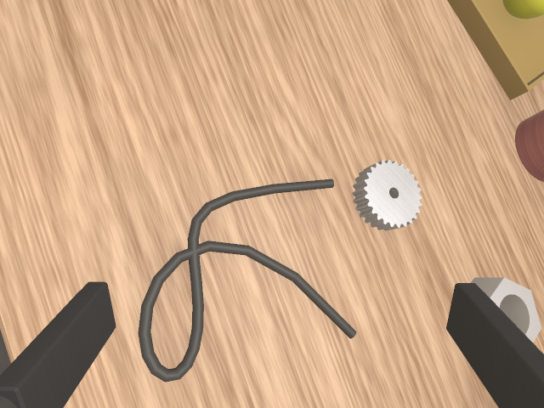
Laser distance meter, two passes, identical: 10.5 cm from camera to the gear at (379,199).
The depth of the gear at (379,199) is 10.5 cm.
